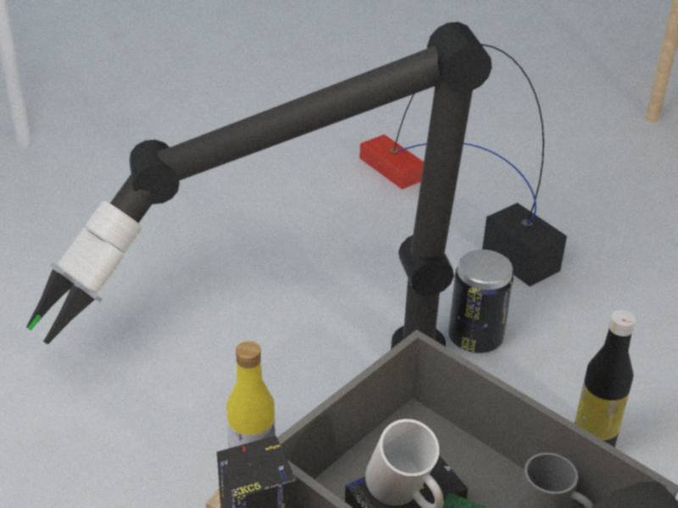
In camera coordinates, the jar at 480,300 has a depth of 154 cm.
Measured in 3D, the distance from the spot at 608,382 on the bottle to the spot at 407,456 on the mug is 28 cm.
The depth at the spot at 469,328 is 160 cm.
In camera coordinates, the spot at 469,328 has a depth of 160 cm.
